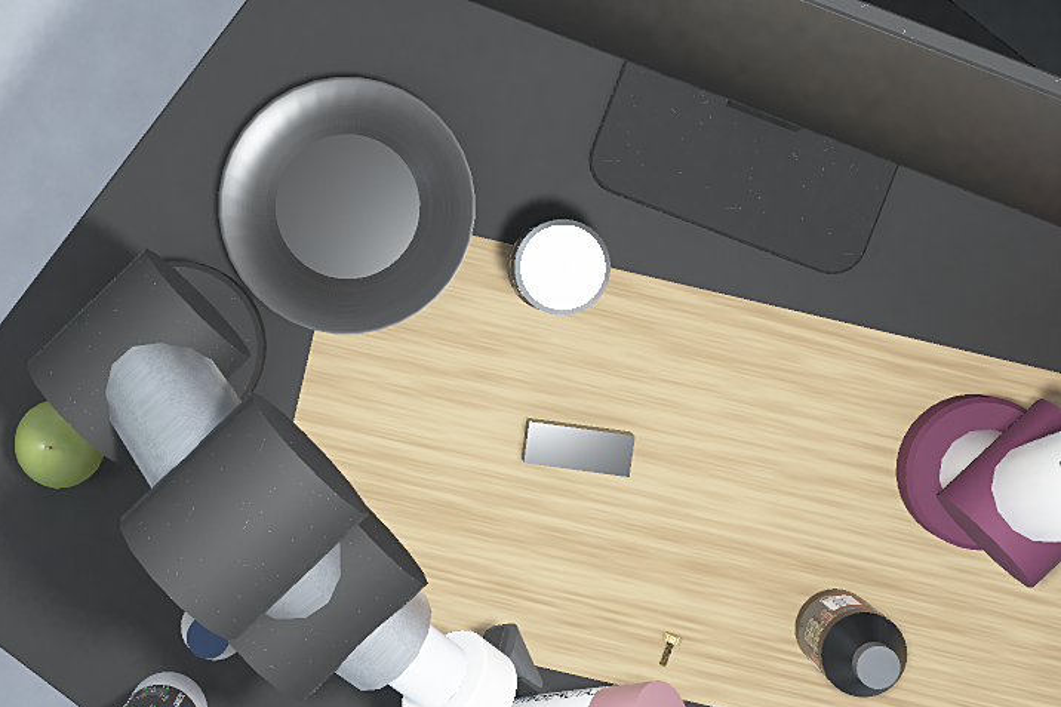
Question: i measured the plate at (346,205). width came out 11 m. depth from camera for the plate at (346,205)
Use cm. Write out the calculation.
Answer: 11 m can't be right, so I'll go by the picture.
Actual size ≈ 18.9 cm
Endpoints: (220, 197), (473, 213)
Size in pixels = √((473 − 220)² + (213 − 197)²) = 254 px
Focal length ≈ 1720 px
Distance from the camera = focal length × actual size / size in pixels = 1720 × 18.9 / 254 = 128.0 cm
